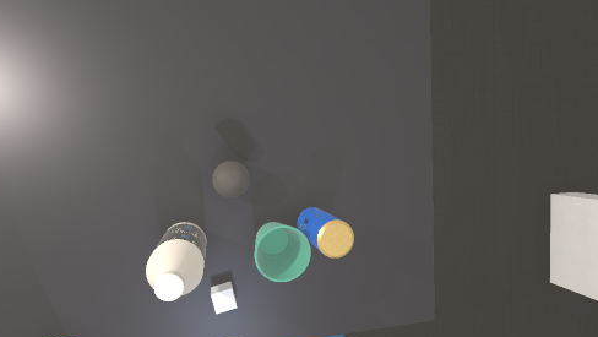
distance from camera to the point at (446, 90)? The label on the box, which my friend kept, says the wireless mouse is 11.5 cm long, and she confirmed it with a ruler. 135.8 cm
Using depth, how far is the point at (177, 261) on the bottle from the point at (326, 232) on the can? 19.4 cm
